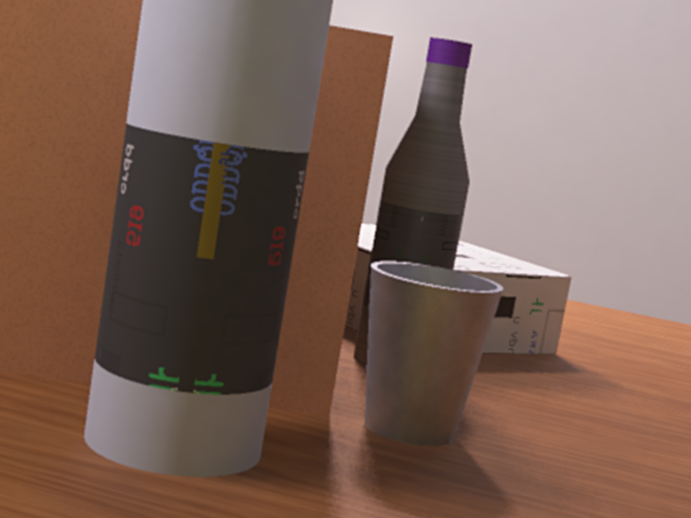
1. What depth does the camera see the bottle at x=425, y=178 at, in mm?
775 millimetres
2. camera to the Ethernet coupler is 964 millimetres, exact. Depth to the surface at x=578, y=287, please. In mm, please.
4196 millimetres
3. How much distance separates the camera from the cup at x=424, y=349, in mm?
624 millimetres
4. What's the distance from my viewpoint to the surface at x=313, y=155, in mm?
641 millimetres
